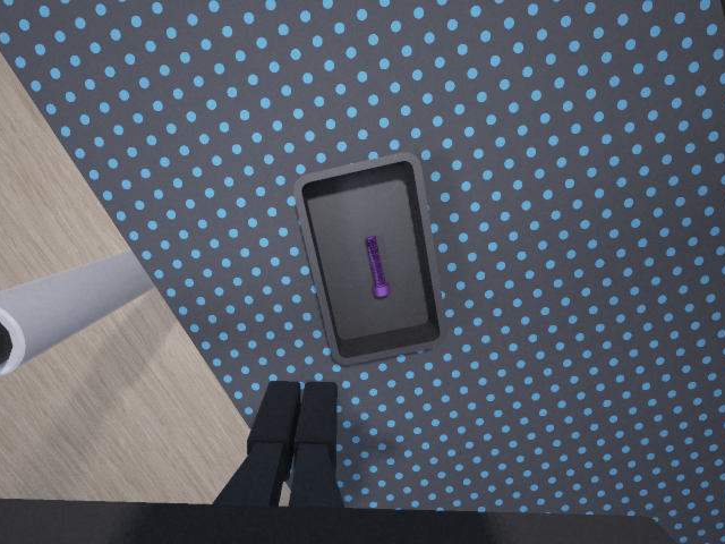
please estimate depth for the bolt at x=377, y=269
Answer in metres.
~0.4 m.
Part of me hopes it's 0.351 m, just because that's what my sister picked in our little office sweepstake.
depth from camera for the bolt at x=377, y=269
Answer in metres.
~0.4 m.
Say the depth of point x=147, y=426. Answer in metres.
~1.356 m.
